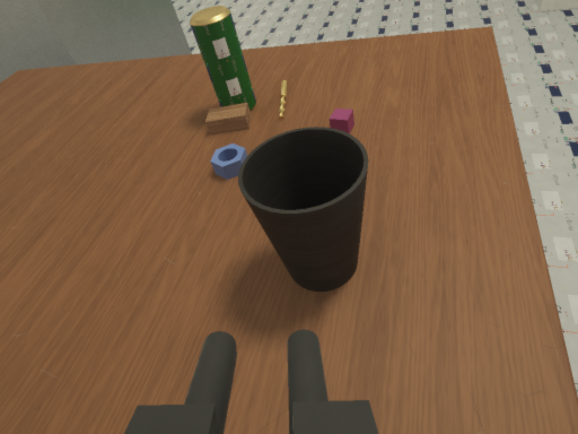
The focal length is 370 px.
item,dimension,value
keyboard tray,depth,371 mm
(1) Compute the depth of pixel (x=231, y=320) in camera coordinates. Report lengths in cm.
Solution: 31cm.
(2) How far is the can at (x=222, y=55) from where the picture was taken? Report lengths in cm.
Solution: Roughly 46.9cm from the viewpoint.
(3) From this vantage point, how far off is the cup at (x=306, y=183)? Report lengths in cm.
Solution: Maybe 31.2cm.
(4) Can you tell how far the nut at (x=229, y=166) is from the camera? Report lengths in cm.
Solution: About 42.9cm.
